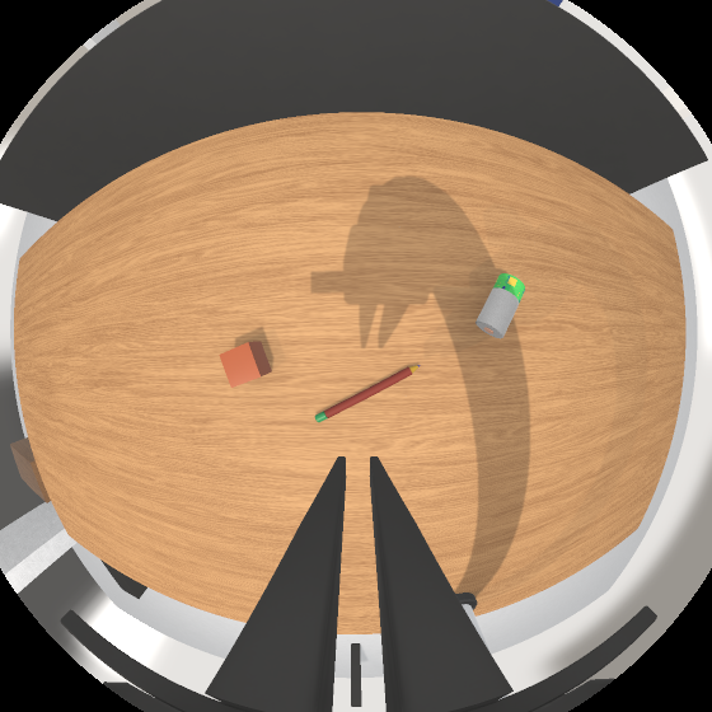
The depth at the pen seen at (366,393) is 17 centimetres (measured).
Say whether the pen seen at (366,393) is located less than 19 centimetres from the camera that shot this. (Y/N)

Y

